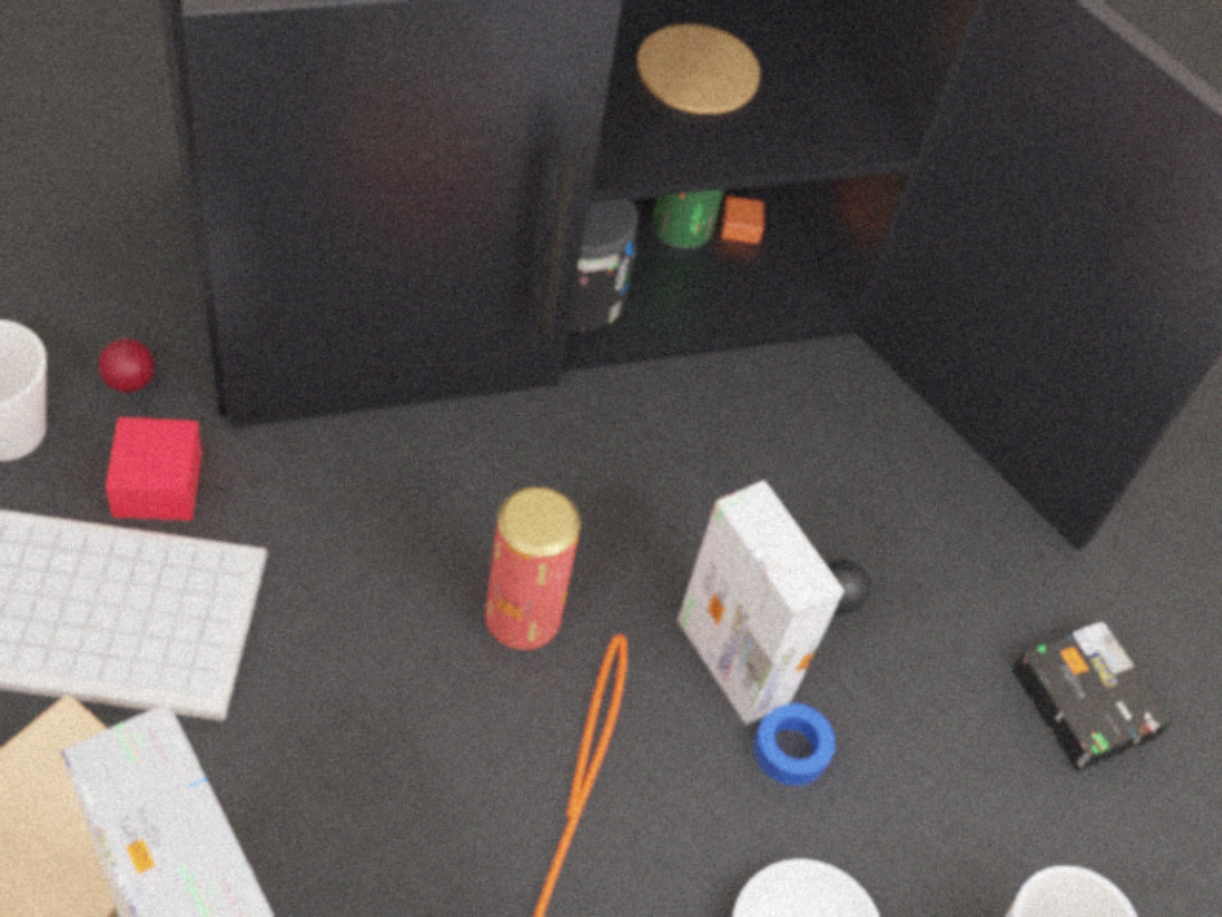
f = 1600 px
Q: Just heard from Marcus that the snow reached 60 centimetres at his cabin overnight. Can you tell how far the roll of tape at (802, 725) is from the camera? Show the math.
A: True span ≈ 5.0 cm
Endpoints: (761, 728), (827, 761)
Apparent span = sqrt((827 - 761)^2 + (761 - 728)^2) = 74 px
Distance = focal length * true span / apparent span = 1600 * 5.0 / 74 = 108.1 cm
